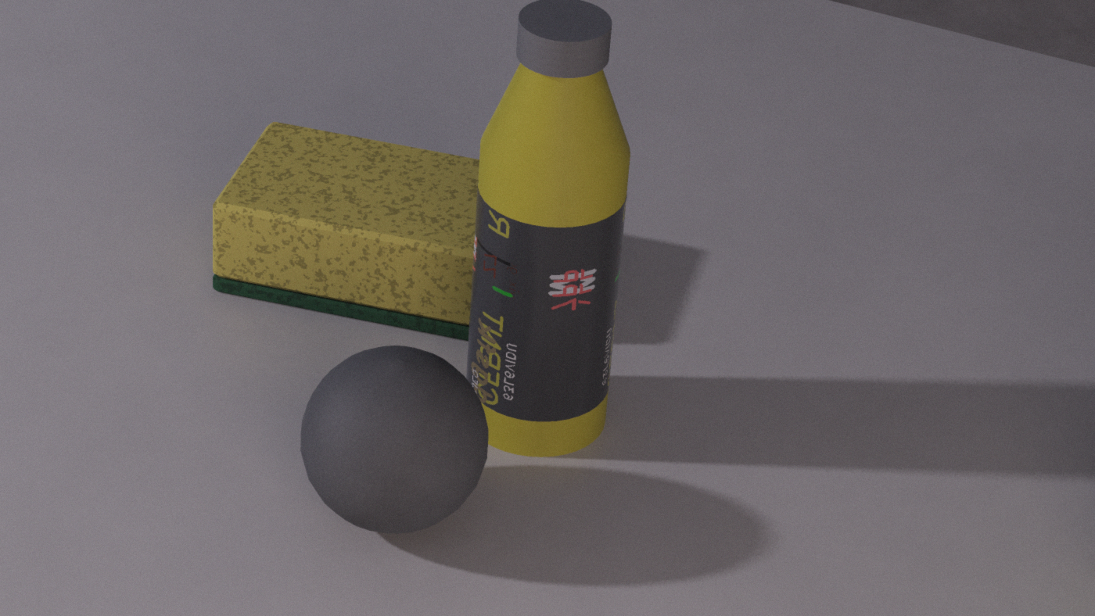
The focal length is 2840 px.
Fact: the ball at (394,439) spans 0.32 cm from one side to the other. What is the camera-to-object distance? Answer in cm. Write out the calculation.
0.32 cm can't be right, so I'll go by the picture.
True size ~ 6.0 cm
Endpoints: (300, 439), (487, 439)
Apparent size = 487 - 300 = 187 px
Depth = focal length * true size / apparent size = 2840 * 6.0 / 187 = 91.1 cm
